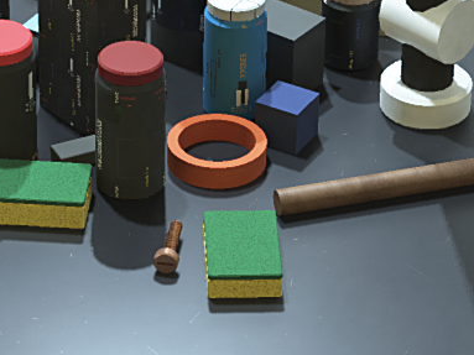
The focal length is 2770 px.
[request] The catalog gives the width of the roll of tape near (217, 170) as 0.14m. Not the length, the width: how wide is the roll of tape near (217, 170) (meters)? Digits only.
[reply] 0.14
